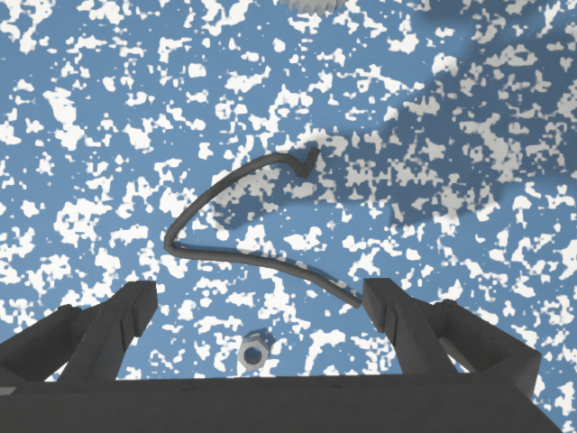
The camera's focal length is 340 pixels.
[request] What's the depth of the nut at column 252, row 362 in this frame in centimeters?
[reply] 19.7 cm
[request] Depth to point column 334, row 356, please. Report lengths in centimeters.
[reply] 20.7 cm
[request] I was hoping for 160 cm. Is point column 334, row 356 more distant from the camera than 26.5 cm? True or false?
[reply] False
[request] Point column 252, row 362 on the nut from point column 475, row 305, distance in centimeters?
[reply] 13.9 cm
